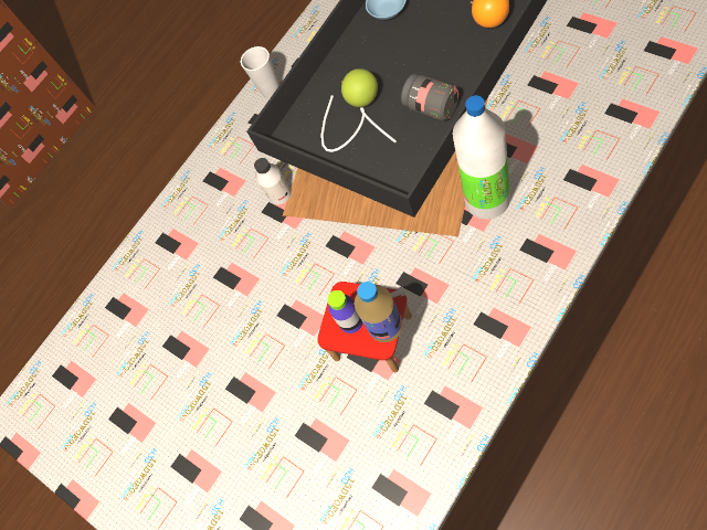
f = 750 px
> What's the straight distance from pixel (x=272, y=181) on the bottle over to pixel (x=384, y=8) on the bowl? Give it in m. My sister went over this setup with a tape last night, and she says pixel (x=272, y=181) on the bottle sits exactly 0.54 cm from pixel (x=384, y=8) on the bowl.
0.54 cm can't be right. It looks like about 0.54m.
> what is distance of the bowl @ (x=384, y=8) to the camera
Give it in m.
about 1.73m
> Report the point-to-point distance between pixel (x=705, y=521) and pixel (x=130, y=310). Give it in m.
about 1.36m
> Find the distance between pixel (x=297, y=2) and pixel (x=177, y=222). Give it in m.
about 1.38m
